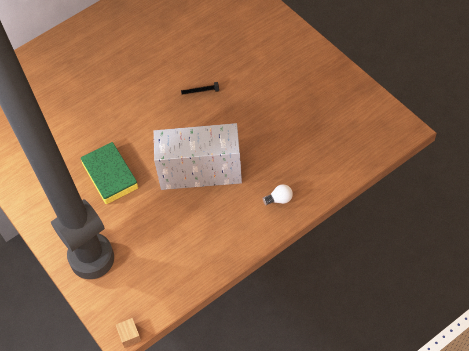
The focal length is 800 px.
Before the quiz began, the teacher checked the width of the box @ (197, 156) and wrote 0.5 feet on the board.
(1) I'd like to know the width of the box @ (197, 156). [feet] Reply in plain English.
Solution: 0.5 feet wide.
